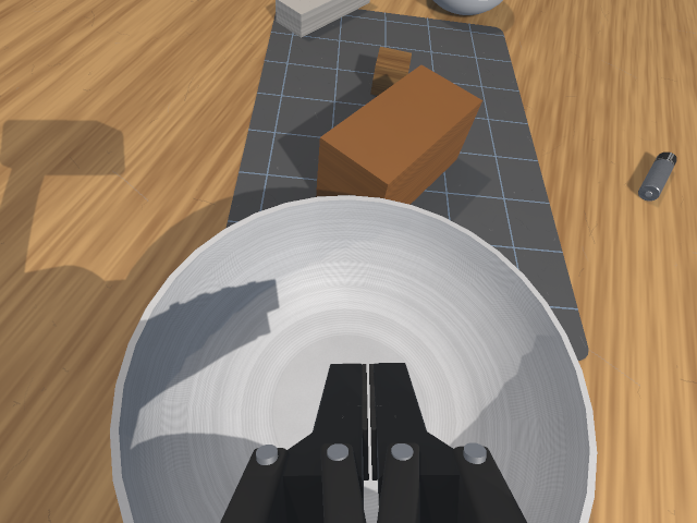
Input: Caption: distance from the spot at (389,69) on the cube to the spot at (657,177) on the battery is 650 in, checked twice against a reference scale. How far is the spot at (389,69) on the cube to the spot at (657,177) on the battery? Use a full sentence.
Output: Roughly 8.8 in. The 650 in figure must have the wrong number or unit.
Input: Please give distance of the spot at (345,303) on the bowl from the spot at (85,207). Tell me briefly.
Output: Just about 7.1 in.
